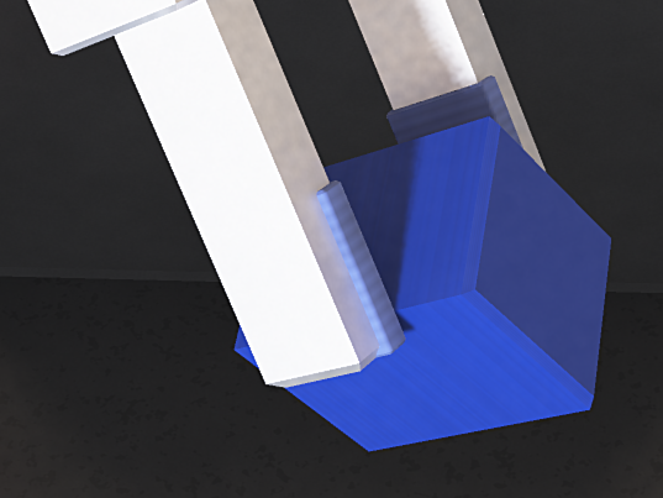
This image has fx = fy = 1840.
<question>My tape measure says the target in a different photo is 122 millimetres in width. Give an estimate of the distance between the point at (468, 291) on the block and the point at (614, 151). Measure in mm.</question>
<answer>408</answer>
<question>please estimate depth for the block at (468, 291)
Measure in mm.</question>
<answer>284</answer>
